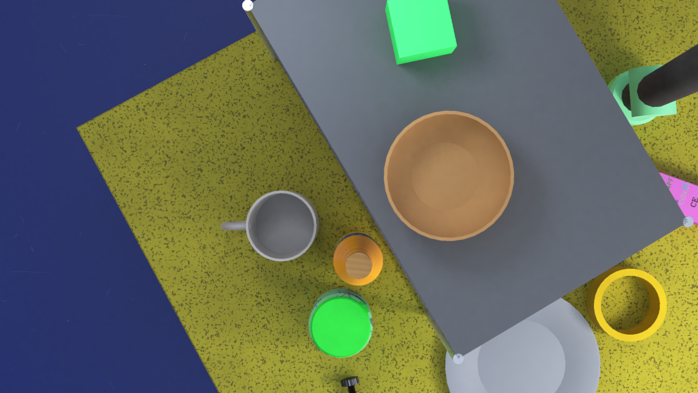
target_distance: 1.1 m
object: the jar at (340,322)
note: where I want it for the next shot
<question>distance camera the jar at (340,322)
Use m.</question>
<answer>1.377</answer>
